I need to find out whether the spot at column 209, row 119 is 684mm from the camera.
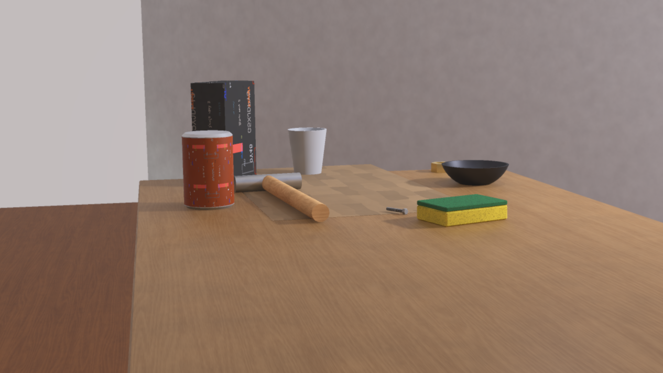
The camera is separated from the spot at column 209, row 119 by 1547mm.
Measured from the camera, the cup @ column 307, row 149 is 1678mm away.
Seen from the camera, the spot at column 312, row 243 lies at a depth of 1096mm.
